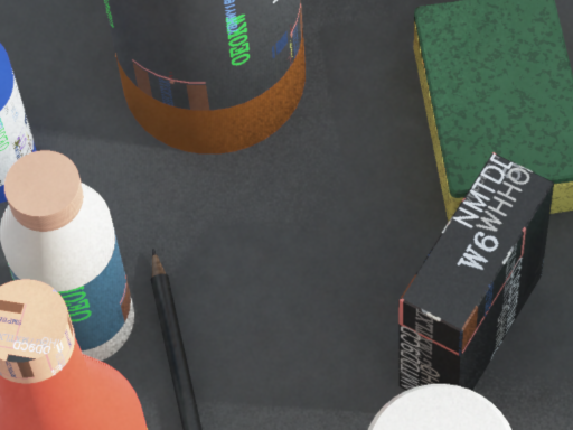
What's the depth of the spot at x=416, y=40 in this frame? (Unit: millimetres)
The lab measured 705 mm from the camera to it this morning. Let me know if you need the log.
Based on your figure, 705 mm.
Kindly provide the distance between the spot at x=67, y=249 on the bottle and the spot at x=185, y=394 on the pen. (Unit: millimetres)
Straight line: 74 mm.
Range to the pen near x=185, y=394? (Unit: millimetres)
That's 658 mm.
